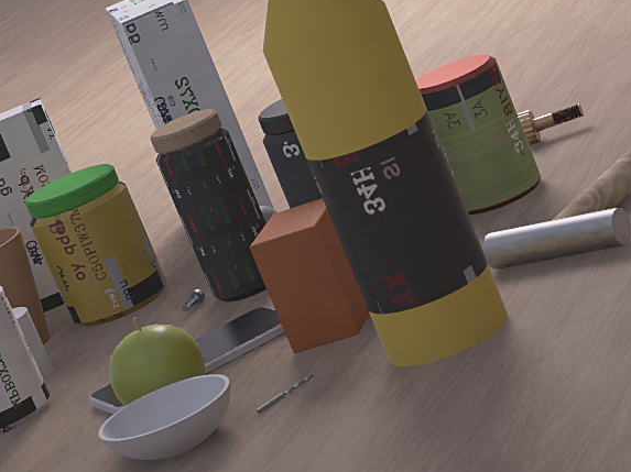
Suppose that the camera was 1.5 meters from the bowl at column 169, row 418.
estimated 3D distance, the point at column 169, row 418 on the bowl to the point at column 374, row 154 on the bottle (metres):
0.2
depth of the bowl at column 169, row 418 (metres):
1.5
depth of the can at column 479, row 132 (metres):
1.7
